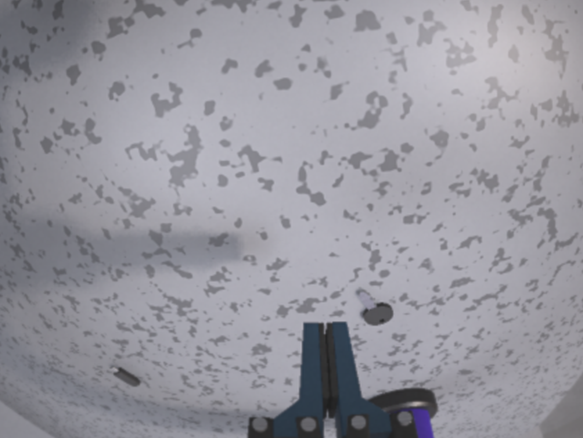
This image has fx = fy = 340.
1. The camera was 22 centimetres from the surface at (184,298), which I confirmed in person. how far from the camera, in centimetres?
22cm
